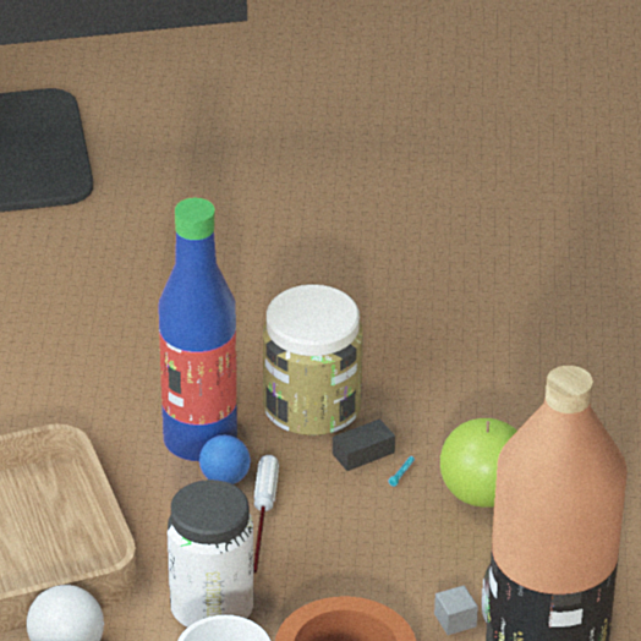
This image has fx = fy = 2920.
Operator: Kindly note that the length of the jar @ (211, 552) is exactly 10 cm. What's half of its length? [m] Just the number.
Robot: 0.05
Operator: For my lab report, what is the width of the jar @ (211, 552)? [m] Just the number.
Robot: 0.06
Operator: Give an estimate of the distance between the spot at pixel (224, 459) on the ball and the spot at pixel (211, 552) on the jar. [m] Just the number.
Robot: 0.16
